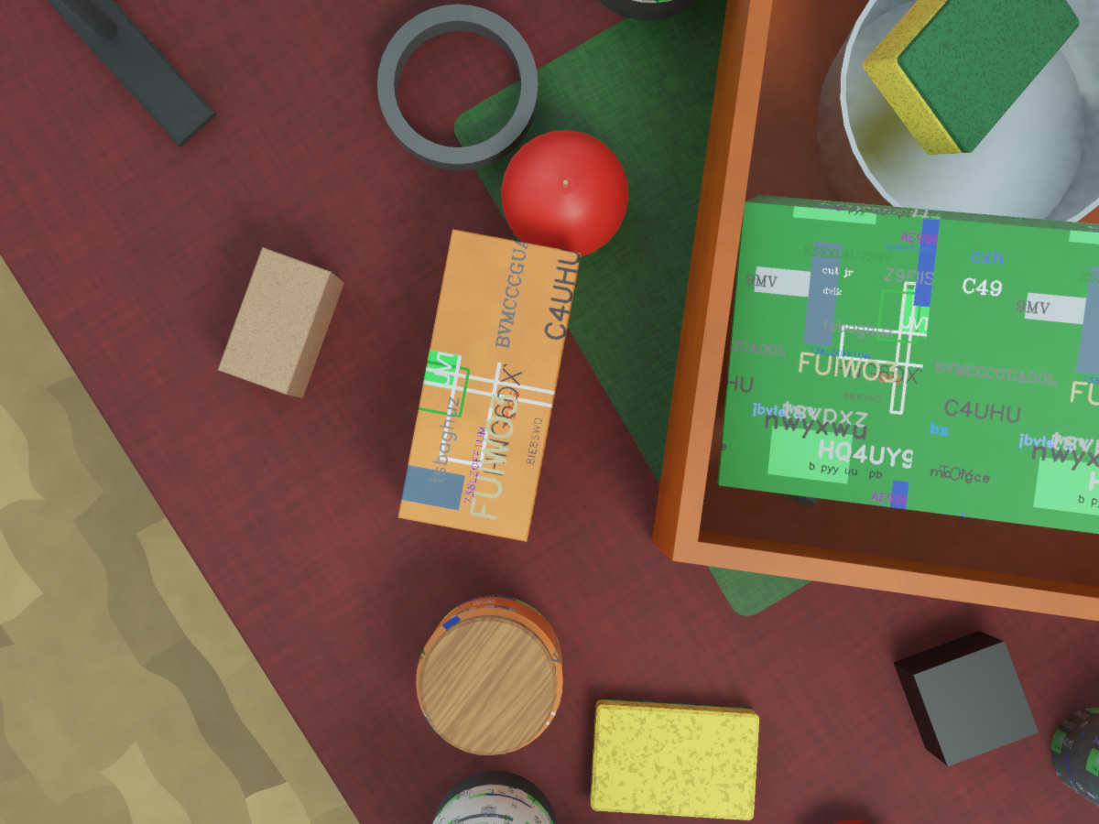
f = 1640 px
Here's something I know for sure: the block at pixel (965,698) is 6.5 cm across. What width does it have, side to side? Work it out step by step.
Real span = 6.5 cm (as stated)
No estimate is needed, so the answer is 6.5 cm.
